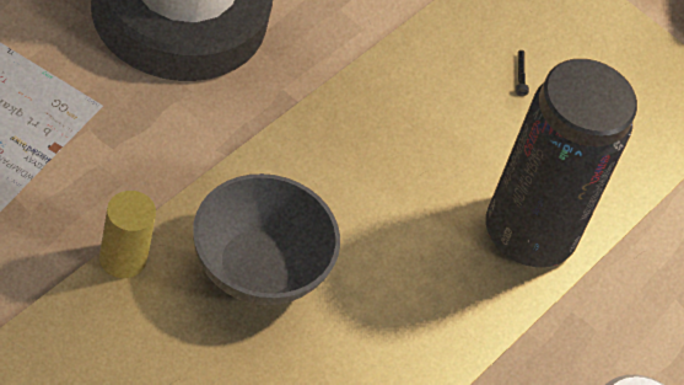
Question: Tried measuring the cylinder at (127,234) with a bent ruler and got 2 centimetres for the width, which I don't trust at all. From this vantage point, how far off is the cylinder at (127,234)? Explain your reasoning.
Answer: True span ≈ 2.8 cm
Edges: (103, 230), (150, 238)
Apparent span = √((150 − 103)² + (238 − 230)²) = 48 px
Focal length ≈ 1980 px
Depth = focal length × true span ÷ apparent span = 1980 × 2.8 ÷ 48 = 115.5 cm
